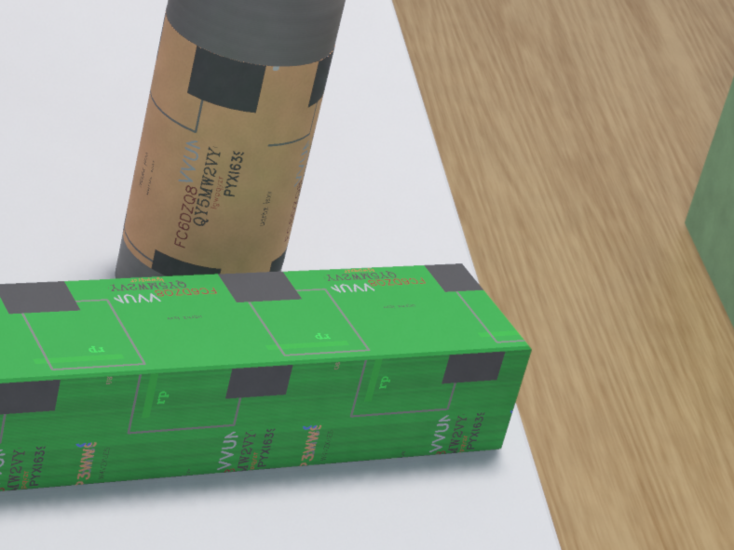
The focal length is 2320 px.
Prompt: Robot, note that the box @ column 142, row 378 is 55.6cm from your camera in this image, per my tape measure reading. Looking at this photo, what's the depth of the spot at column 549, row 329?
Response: 239.8cm

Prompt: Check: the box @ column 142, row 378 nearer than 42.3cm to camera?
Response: no

